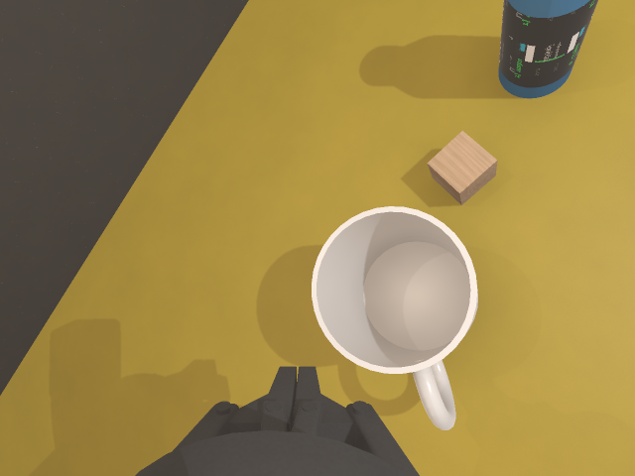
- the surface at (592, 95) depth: 267 mm.
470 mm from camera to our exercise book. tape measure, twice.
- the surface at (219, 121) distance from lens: 391 mm.
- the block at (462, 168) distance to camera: 261 mm.
